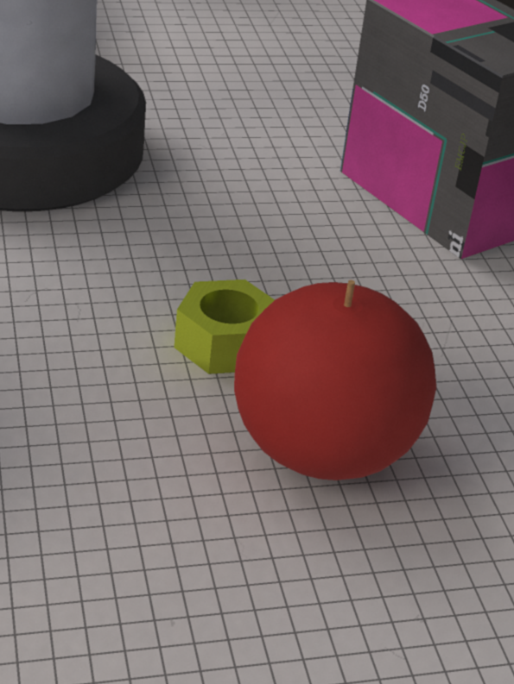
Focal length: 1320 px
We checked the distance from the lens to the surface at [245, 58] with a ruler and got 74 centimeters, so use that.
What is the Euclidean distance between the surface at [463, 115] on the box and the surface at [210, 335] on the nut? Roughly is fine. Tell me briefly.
Straight line: 16 centimeters.
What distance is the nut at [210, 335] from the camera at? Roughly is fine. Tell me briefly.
The depth is 50 centimeters.
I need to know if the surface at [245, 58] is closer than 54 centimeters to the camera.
No.
